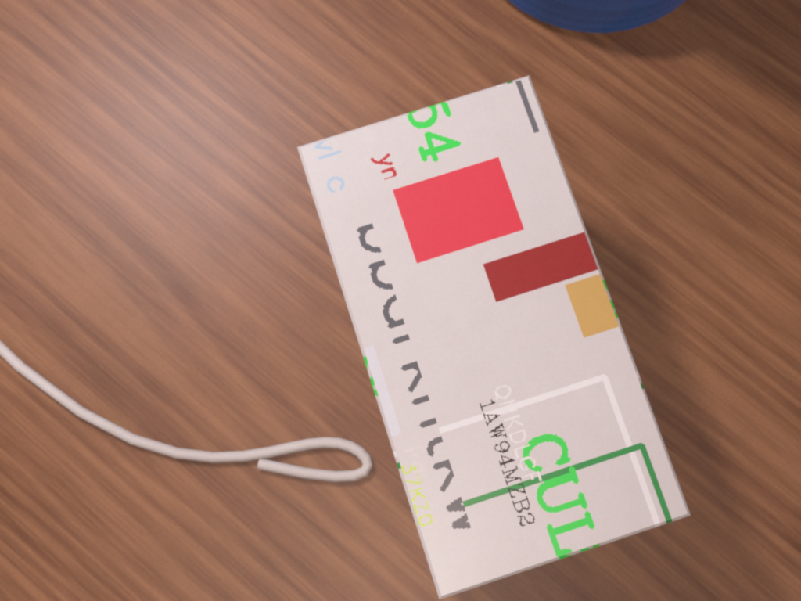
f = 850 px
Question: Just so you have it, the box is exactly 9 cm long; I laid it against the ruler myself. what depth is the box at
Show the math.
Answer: Physical size ≈ 9.0 cm (from the question)
Opposite edges: (416, 110), (565, 557)
Apparent size = √((565 − 416)² + (557 − 110)²) = 471 px
Distance = focal length × physical size ÷ apparent size = 850 × 9.0 ÷ 471 = 16.2 cm
